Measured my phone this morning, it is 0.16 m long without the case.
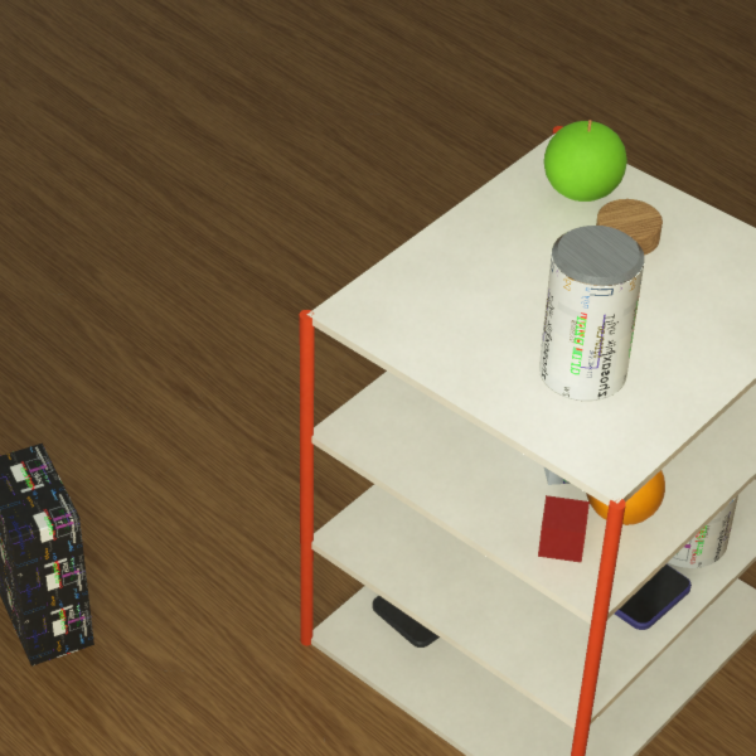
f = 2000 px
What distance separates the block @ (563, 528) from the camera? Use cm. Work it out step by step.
Real size ≈ 3.2 cm
Opposite edges: (542, 526), (585, 532)
Size in the image = √((585 - 542)² + (532 - 526)²) = 43 px
Distance from the camera = focal length · real size / size in the image = 2000 · 3.2 / 43 = 148.8 cm
